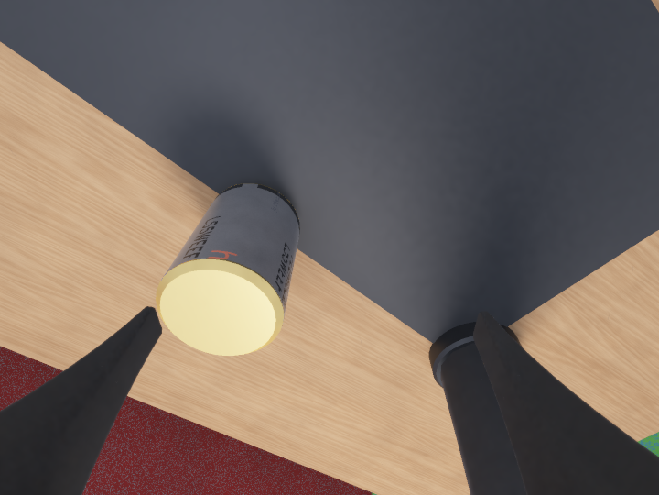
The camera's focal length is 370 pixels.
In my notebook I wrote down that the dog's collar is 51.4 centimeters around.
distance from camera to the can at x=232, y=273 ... 19.7 centimeters
